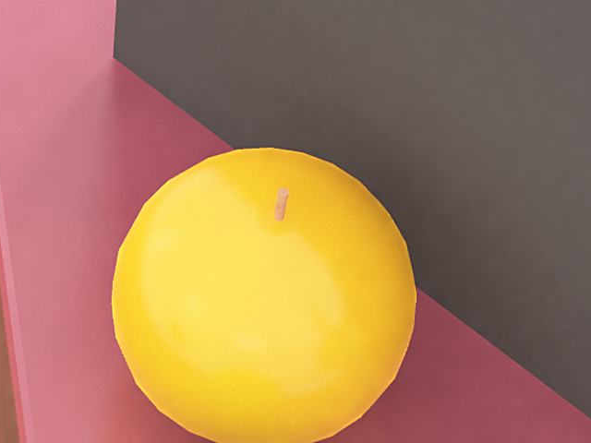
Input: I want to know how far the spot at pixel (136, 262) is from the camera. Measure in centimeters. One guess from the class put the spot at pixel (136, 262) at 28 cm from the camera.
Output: Roughly 50 cm.
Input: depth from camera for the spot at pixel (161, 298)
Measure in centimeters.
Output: Roughly 49 cm.
